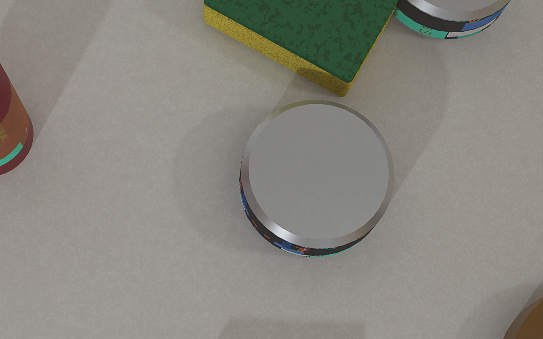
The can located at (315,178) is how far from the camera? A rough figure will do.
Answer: The can located at (315,178) sits about 0.5 meters away.
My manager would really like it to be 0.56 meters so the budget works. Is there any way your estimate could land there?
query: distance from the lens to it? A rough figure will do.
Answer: I'd say 0.5 meters.
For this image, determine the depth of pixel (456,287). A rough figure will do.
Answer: Maybe 0.53 meters.
